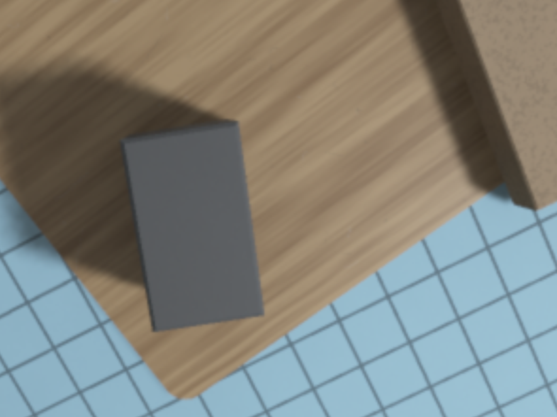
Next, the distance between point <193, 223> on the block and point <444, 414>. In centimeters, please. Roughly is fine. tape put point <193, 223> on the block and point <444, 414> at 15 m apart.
That 15 m doesn't fit this picture. I'd estimate 15 cm.
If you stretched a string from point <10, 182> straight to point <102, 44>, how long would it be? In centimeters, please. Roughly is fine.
6 cm
